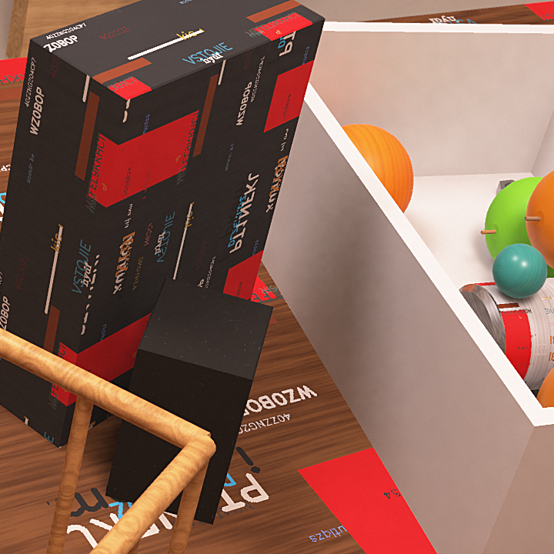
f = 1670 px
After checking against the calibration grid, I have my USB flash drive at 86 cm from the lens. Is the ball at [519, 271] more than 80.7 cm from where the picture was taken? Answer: Yes.
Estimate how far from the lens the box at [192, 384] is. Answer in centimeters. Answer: ~81 cm.
